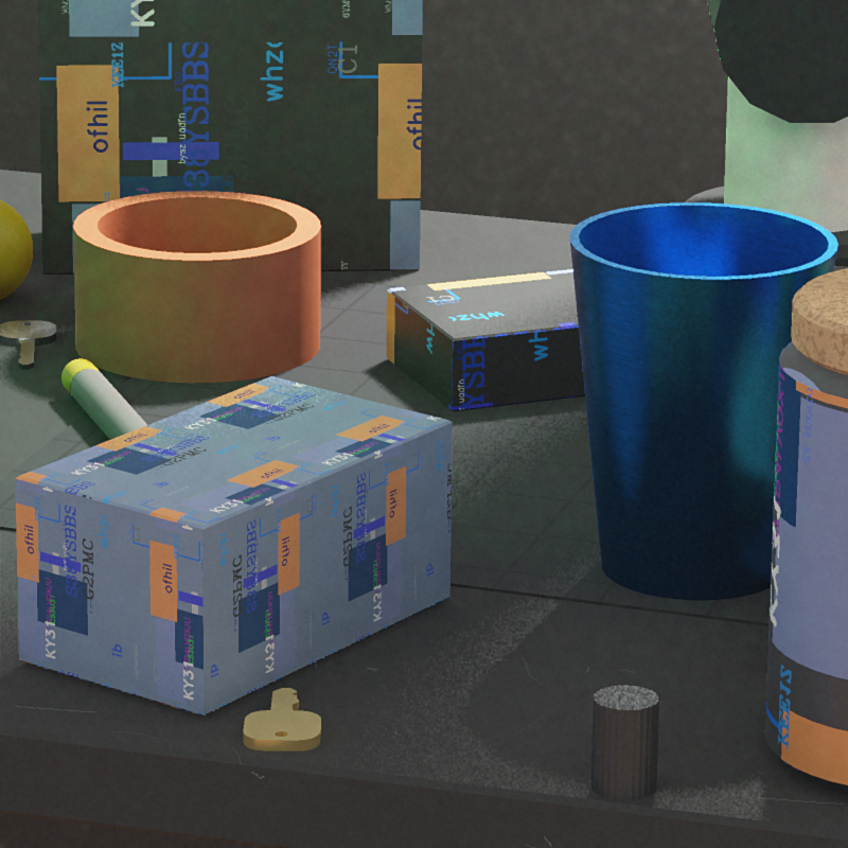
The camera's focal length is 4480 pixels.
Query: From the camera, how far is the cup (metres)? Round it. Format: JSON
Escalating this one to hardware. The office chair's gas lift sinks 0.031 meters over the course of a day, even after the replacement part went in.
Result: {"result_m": 1.4}
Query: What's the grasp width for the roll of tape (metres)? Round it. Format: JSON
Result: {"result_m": 0.1}
